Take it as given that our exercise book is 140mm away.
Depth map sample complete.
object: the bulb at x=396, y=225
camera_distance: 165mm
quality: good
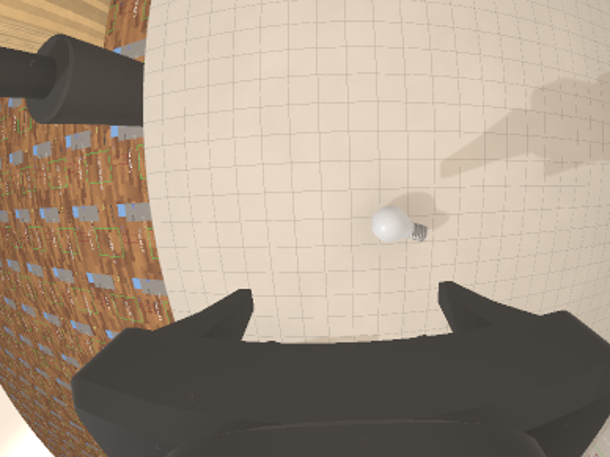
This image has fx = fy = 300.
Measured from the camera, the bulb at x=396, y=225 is 165mm away.
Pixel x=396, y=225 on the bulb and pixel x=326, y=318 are 90mm apart.
